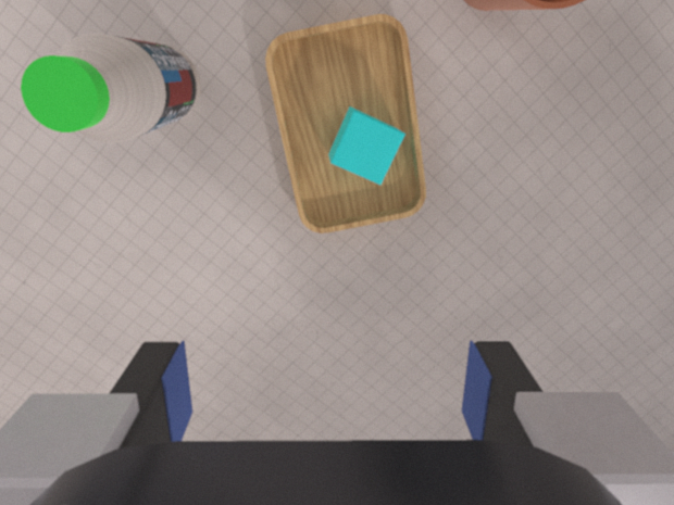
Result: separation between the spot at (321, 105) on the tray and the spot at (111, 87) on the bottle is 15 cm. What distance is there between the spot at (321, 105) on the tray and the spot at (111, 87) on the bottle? 15 cm
